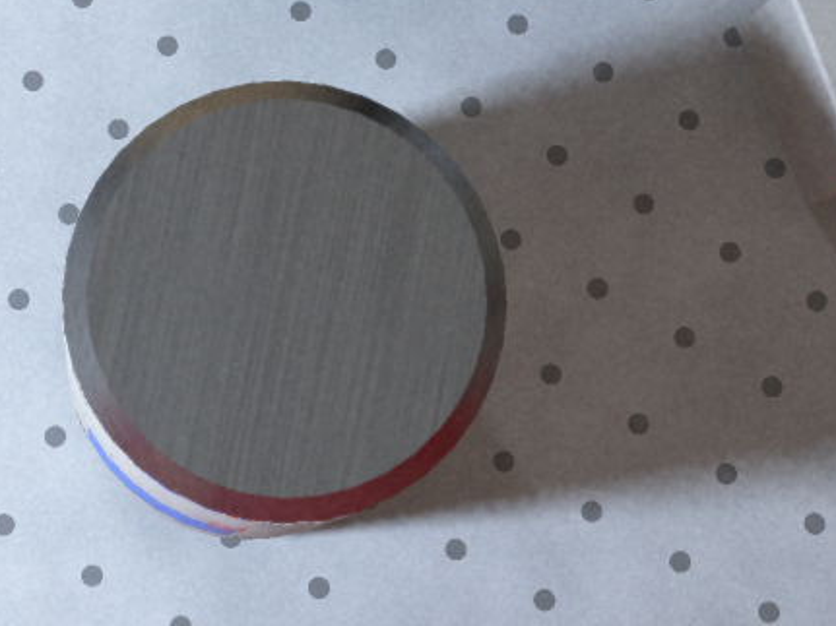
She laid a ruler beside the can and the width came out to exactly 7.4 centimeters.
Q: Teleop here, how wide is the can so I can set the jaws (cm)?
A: 7.4 centimeters
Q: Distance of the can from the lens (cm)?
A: around 41.9 centimeters
